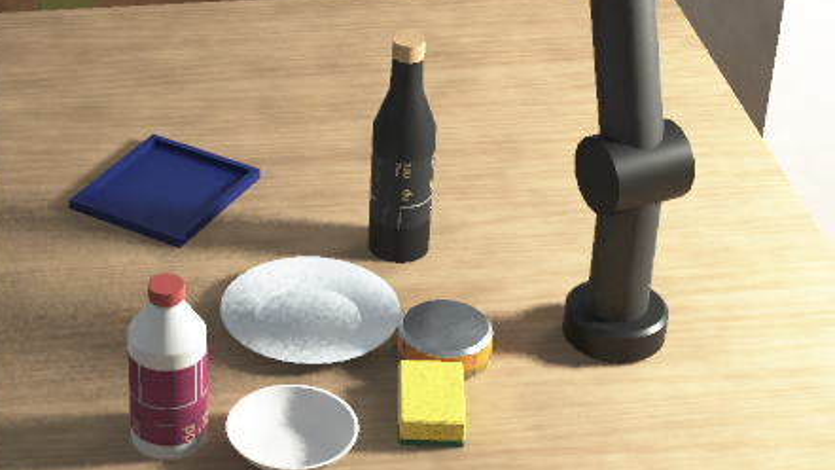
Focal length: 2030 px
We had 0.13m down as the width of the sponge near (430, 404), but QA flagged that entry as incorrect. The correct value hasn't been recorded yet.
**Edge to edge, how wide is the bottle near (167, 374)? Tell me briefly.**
roughly 0.06m

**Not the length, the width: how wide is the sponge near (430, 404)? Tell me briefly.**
Something like 0.06m.

